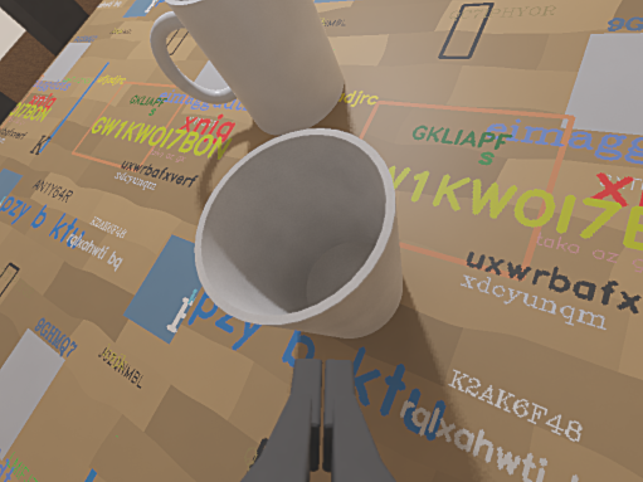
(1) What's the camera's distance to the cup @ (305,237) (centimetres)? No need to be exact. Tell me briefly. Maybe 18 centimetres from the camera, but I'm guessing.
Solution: Close to 20 centimetres.
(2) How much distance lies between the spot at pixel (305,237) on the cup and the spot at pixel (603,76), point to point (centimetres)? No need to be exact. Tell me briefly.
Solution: Approximately 18 centimetres.
